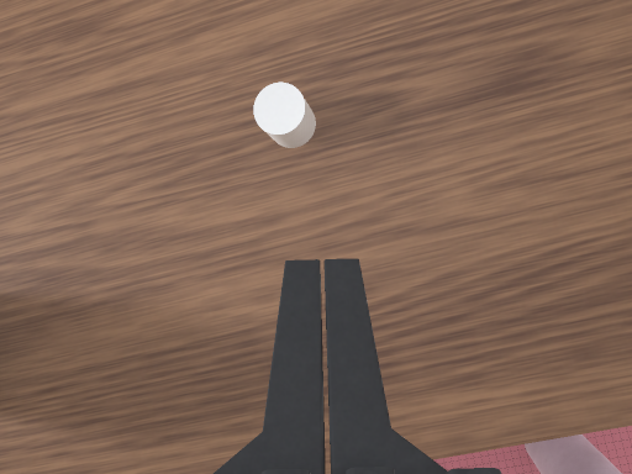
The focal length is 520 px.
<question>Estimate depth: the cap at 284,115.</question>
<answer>19.9 cm</answer>
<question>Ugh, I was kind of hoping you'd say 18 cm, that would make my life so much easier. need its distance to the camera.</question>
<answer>19.9 cm</answer>
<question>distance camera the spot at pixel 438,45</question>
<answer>21.3 cm</answer>
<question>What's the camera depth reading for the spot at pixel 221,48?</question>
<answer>23 cm</answer>
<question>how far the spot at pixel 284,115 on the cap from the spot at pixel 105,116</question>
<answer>9.3 cm</answer>
